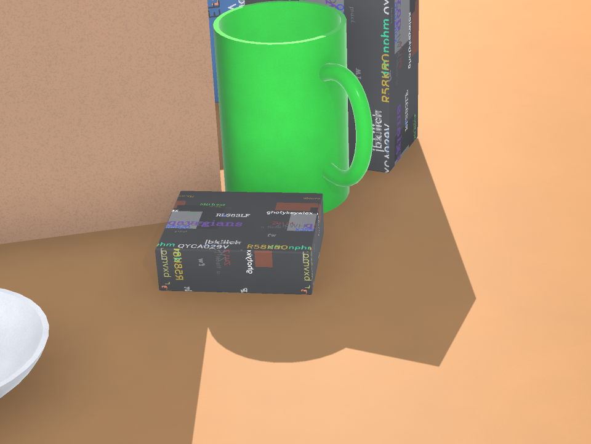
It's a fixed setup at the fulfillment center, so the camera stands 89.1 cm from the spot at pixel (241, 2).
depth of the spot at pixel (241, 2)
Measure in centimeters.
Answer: According to the information above, 89.1 cm.
